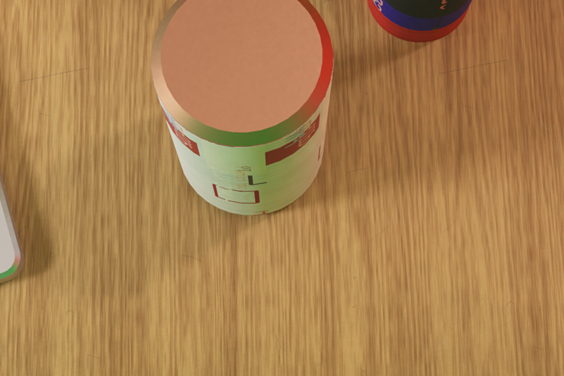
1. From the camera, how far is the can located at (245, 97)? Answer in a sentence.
Relative to the camera, the can located at (245, 97) sits at a depth of 41.3 cm.
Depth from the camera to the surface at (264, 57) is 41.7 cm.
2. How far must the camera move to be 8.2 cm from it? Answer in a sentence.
It works out to 33.5 cm.
